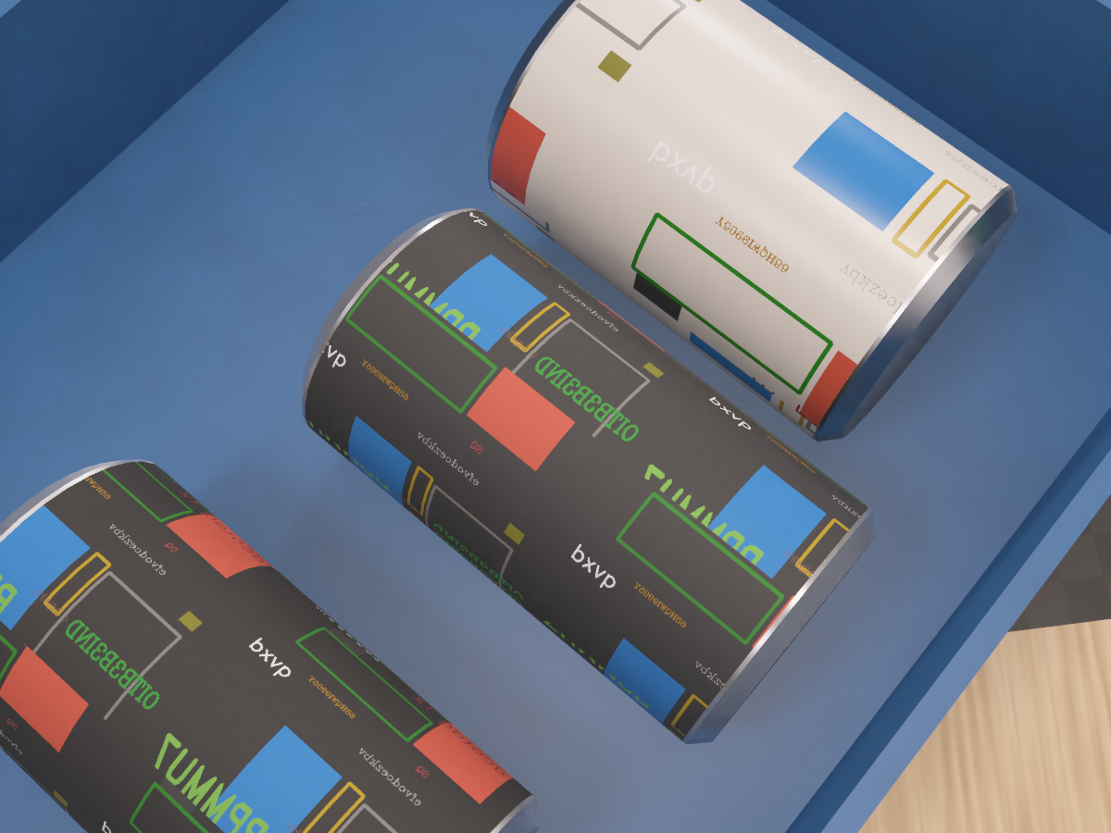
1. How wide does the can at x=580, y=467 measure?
My estimate is 64 mm.
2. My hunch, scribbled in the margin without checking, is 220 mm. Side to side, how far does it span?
Approximately 64 mm.
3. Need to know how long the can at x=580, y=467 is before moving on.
I'd put the can at x=580, y=467 at 121 mm.
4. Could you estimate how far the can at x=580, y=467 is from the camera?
Estimated at 298 mm.
